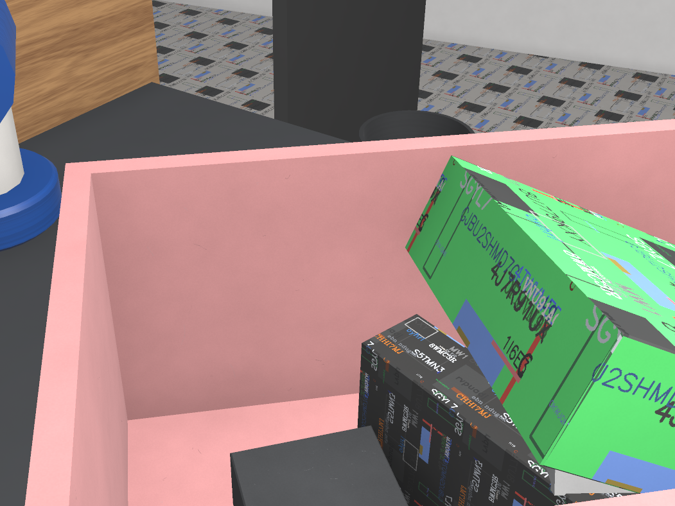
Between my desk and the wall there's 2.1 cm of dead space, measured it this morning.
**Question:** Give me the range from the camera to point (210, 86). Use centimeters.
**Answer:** 323.7 cm

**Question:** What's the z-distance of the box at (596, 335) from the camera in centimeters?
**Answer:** 30.5 cm

